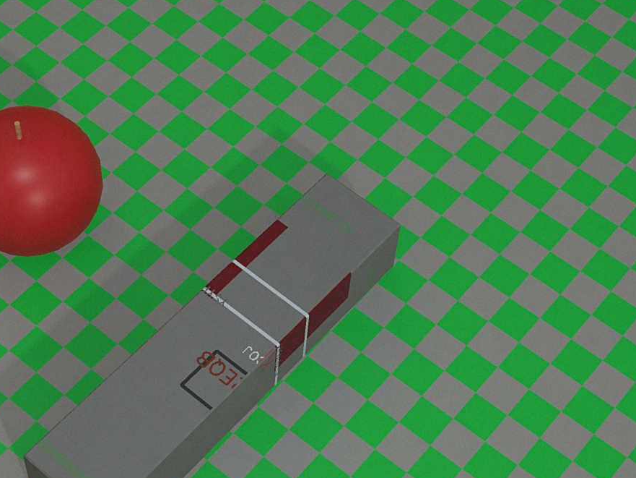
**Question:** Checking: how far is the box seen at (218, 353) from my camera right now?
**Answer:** 64.3 centimetres.

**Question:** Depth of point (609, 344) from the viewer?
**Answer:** 70.2 centimetres.

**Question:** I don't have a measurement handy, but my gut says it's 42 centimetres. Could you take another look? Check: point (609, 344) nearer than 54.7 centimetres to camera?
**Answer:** No.

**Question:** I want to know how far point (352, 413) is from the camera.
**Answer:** 67.2 centimetres.

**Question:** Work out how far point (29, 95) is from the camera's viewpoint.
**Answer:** 76.7 centimetres.

